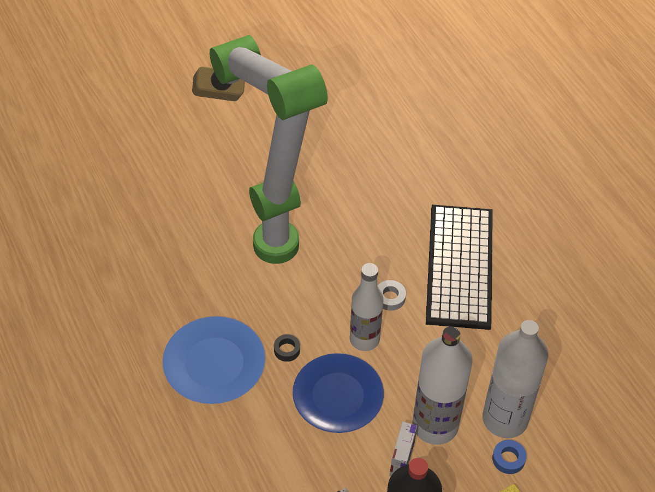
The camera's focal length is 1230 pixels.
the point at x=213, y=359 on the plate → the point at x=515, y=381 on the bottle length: 60 centimetres
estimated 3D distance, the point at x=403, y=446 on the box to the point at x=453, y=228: 56 centimetres
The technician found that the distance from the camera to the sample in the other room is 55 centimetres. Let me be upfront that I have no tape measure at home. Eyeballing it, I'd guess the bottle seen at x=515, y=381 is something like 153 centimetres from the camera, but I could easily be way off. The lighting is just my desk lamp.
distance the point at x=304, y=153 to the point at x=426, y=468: 99 centimetres
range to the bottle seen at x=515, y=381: 214 centimetres
